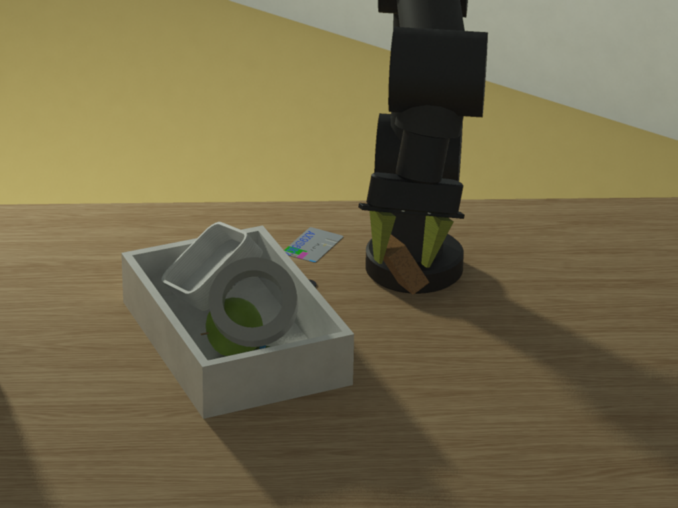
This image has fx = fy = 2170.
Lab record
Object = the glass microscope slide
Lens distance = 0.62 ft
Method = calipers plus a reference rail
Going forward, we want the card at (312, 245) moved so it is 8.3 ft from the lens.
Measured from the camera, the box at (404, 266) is 8.5 ft away.
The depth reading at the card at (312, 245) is 9.9 ft.
